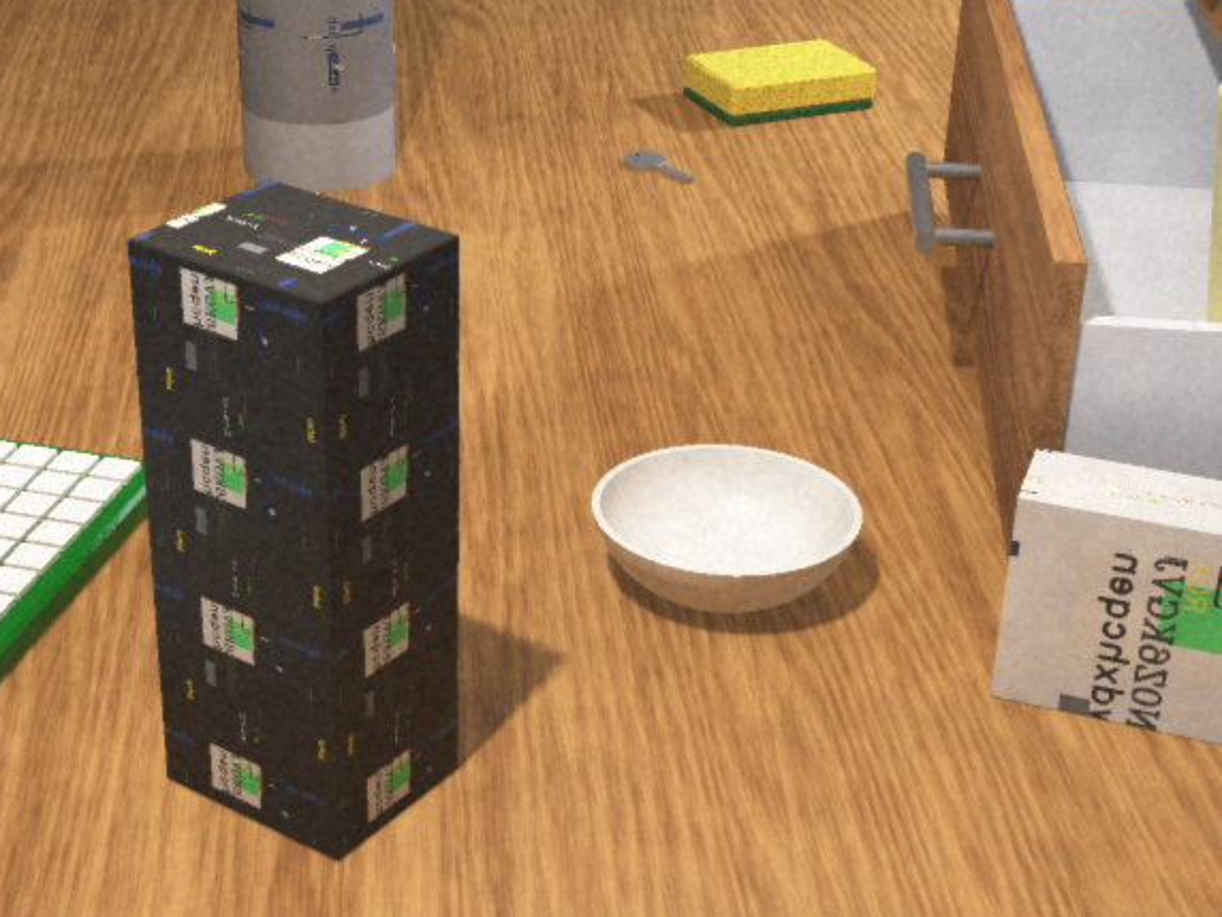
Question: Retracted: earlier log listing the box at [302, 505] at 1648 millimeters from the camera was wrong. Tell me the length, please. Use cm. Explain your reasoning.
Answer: Distance ≈ 71.9 cm
Edge pixels: (293, 187), (293, 838)
Apparent size = 838 - 187 = 651 px
Focal length ≈ 2220 px
Physical size = distance * apparent size / focal length = 71.9 * 651 / 2220 = 21.1 cm
